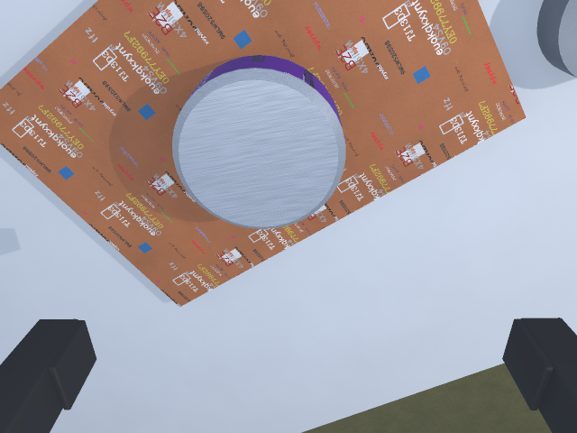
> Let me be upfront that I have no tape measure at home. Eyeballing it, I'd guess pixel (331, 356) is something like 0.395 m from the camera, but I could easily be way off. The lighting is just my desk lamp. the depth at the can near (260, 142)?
Approximately 0.206 m
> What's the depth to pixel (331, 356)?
Approximately 0.353 m
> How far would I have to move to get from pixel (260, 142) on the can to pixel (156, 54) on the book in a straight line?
Approximately 0.072 m
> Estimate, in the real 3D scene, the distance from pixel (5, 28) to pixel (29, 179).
Approximately 0.088 m
